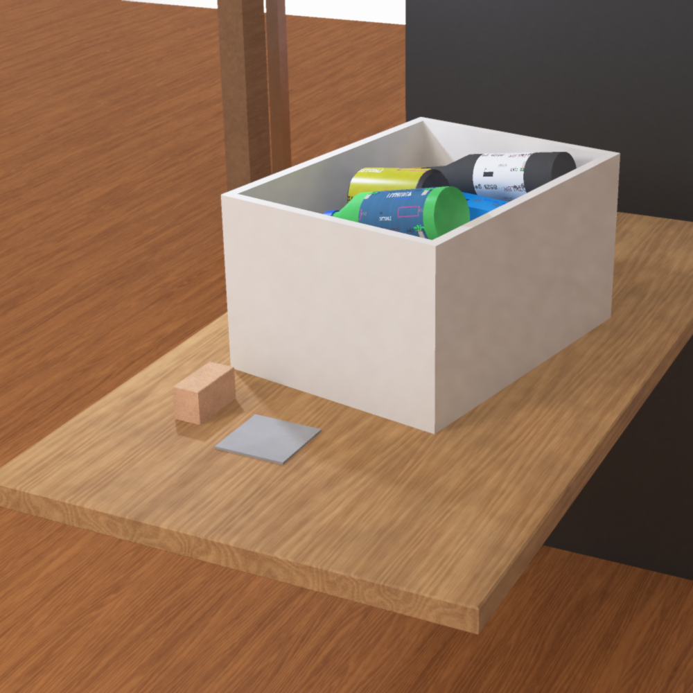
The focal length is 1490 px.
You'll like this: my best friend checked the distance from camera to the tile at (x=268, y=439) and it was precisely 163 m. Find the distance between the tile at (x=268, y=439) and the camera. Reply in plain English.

That 163 m doesn't fit this picture. I'd estimate 163 centimeters.

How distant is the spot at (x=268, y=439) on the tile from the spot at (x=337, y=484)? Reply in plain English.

Looks like 12 centimeters.

